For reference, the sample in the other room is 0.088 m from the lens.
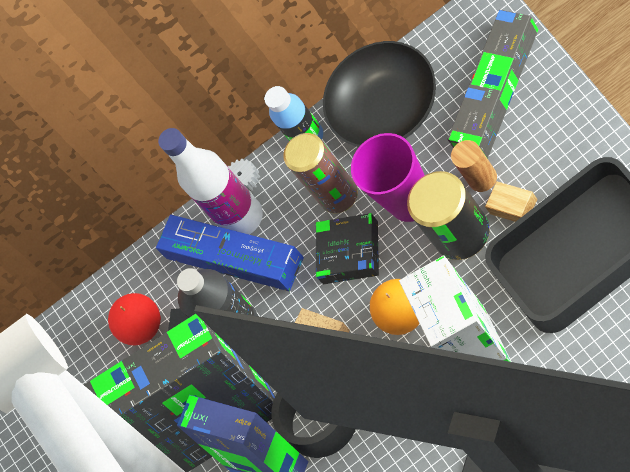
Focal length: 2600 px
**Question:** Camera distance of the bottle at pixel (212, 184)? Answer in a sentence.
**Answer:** The distance from the camera to the bottle at pixel (212, 184) is 3.21 m.

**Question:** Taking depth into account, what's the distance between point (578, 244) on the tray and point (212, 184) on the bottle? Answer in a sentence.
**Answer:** Measured in 3D, the distance from point (578, 244) on the tray to point (212, 184) on the bottle is 0.46 m.

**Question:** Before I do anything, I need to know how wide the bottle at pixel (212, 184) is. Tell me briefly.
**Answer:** The bottle at pixel (212, 184) measures 0.06 m across.

